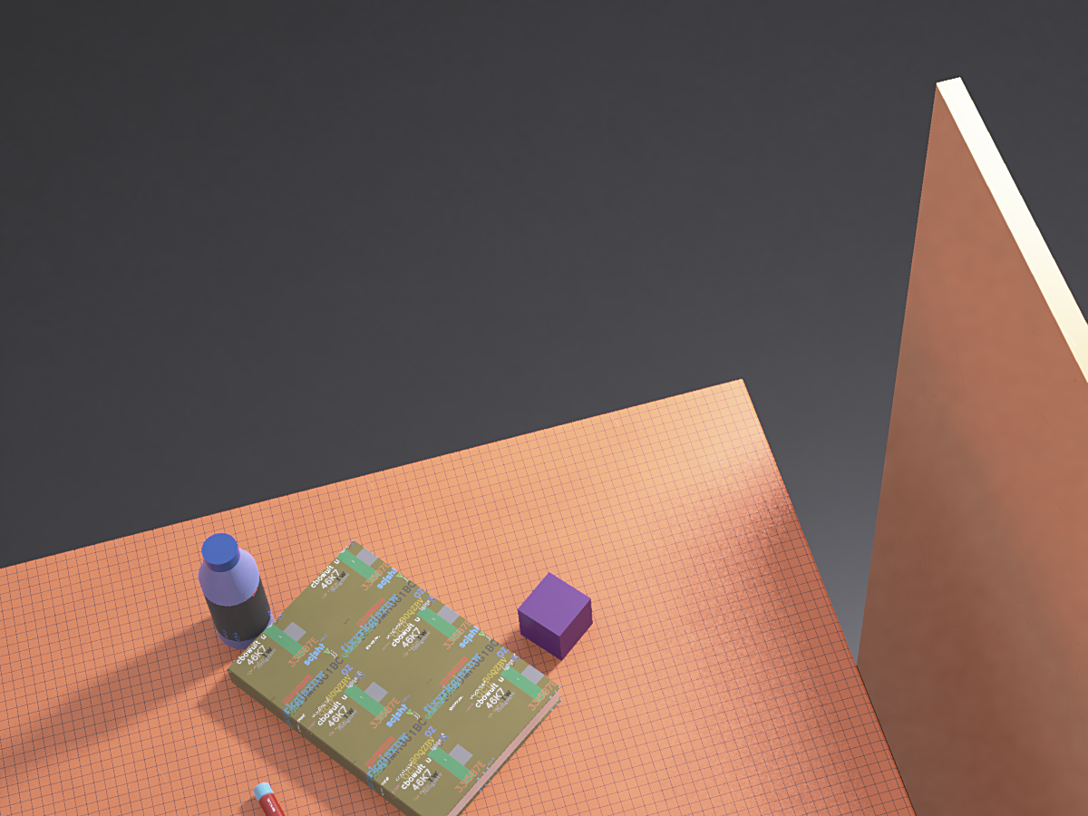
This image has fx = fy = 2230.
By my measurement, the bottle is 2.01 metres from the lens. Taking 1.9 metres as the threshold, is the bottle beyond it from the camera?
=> yes
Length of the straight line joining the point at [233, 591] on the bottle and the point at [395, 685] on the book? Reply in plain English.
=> Straight line: 0.17 metres.
